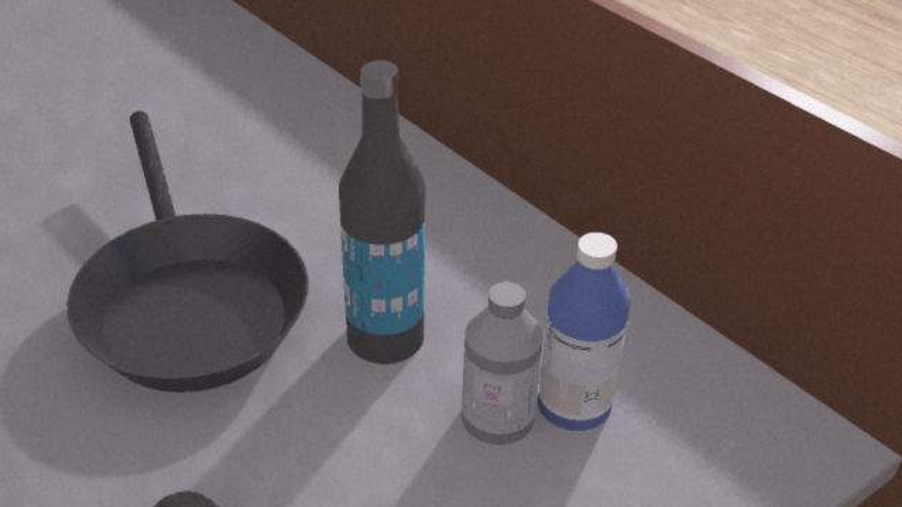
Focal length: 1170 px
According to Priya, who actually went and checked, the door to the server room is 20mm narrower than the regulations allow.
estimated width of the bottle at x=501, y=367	64mm
